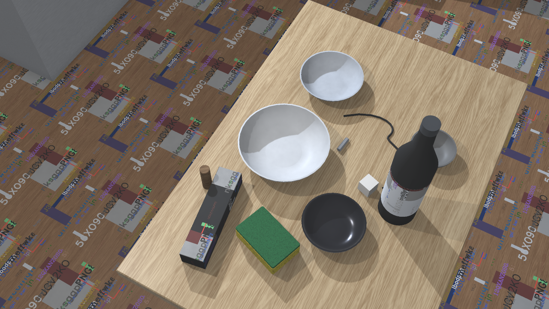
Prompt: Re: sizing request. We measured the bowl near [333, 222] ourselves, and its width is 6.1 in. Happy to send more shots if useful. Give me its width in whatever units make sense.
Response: In reality, the bowl near [333, 222] is 6.1 in wide.

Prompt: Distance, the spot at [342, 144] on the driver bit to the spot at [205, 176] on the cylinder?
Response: The segment joining the spot at [342, 144] on the driver bit and the spot at [205, 176] on the cylinder has a length of 14.8 in.

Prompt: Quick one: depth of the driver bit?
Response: The camera sees the driver bit at a depth of 61 in.

